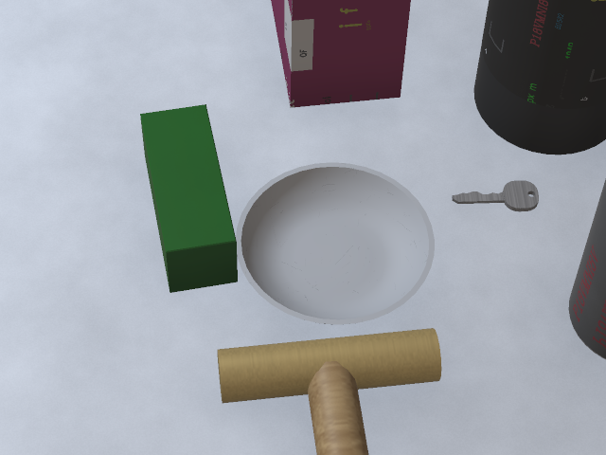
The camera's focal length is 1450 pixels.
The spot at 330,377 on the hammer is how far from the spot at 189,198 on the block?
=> 124 millimetres
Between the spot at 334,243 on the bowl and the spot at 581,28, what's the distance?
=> 172 millimetres
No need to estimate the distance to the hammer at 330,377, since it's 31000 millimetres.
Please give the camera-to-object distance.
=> 31000 millimetres can't be right. It looks like about 713 millimetres.
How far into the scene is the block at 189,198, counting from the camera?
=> 760 millimetres
